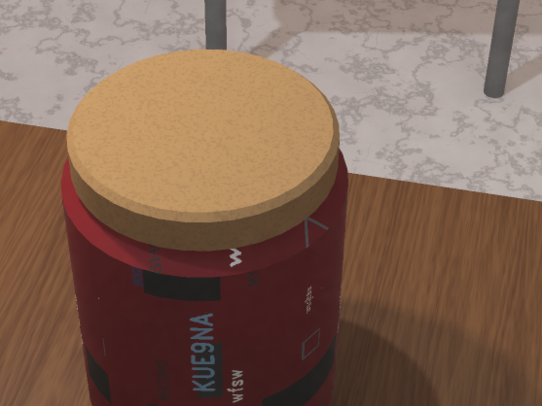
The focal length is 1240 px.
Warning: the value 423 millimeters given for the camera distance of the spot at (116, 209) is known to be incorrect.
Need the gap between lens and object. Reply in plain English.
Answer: Along the camera's viewing axis, the spot at (116, 209) is 348 millimeters out.
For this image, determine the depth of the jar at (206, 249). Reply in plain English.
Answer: The depth of the jar at (206, 249) is 349 millimeters.
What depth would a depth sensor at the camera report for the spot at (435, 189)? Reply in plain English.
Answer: Seen from the camera, the spot at (435, 189) lies at a depth of 535 millimeters.
